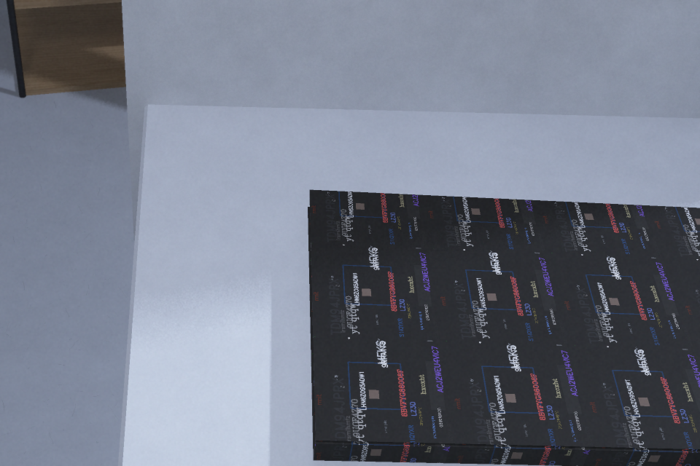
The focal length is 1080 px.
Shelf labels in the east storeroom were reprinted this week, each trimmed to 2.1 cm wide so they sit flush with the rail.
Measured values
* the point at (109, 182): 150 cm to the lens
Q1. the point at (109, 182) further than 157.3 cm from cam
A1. no

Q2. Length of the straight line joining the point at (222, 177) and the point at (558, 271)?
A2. 17.4 cm

